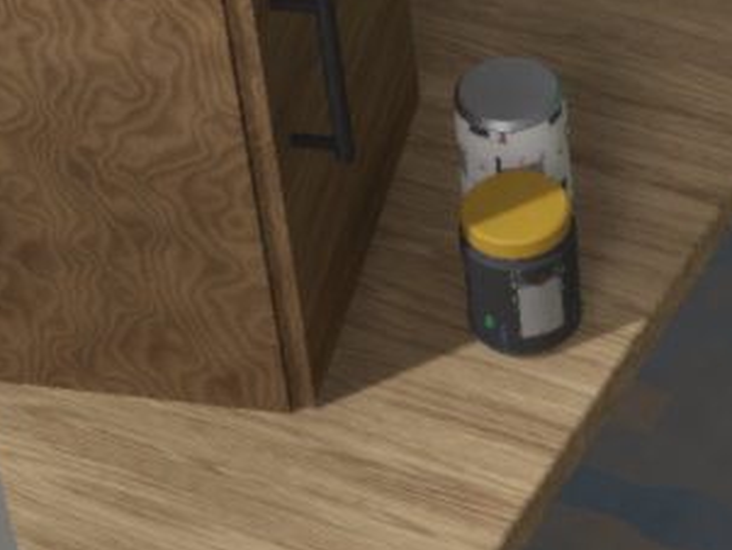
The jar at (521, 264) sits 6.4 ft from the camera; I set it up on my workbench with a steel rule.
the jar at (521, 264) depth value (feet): 6.4
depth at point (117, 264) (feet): 6.3
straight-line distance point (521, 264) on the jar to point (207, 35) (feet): 0.9
